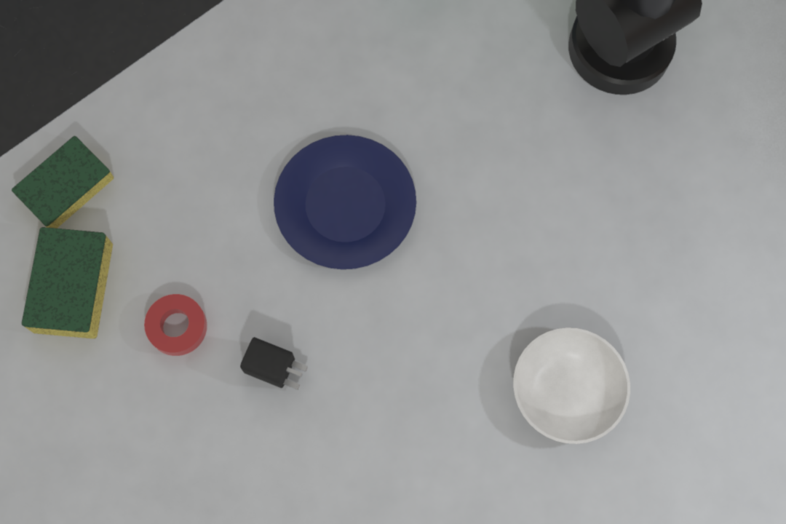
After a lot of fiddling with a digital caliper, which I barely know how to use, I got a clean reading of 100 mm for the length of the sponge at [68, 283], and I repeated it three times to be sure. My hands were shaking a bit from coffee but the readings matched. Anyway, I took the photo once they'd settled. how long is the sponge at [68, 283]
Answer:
100 mm
